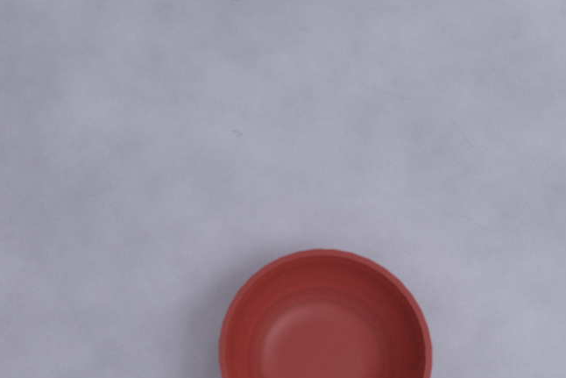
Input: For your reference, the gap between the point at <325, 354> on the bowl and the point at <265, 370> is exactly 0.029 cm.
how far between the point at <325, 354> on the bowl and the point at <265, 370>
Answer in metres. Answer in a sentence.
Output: I think there's been a mix-up: it looks like 0.029m, not 0.029 cm.
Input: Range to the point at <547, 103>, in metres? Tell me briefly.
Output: 0.652m.
